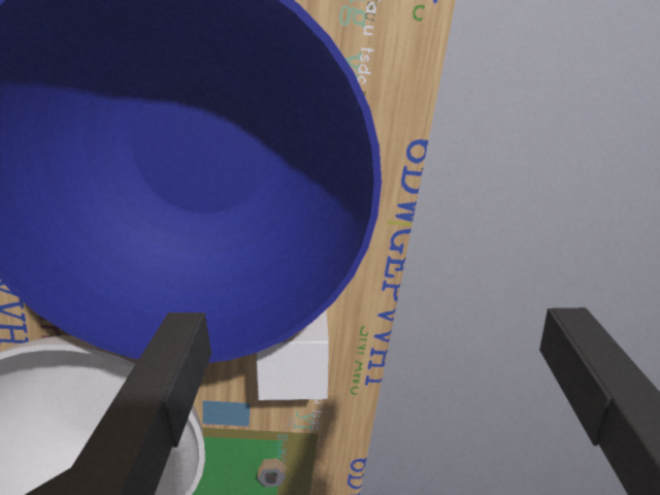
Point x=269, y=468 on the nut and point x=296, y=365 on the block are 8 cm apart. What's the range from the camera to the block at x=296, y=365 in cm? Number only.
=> 19
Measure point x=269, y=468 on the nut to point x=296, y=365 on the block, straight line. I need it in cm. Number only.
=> 8
